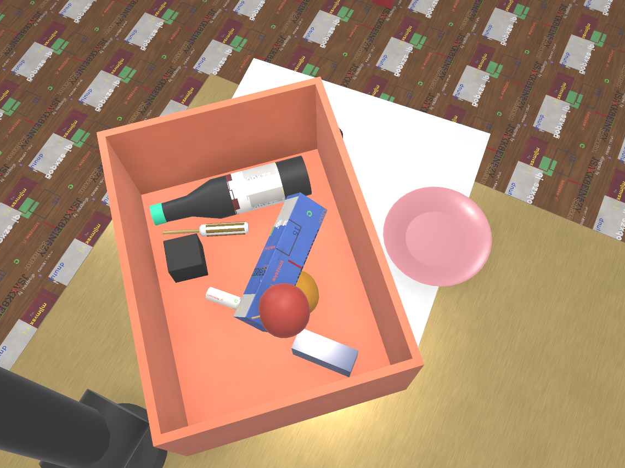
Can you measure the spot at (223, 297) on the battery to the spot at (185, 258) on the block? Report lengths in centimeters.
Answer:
~7.5 cm
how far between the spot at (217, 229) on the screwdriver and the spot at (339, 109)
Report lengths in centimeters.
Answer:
~28.6 cm
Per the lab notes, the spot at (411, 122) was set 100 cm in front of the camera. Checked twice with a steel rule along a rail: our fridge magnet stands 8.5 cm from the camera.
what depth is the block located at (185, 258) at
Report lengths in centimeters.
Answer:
~86.3 cm
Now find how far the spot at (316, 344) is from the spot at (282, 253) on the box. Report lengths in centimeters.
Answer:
~13 cm
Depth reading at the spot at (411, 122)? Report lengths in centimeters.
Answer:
100 cm
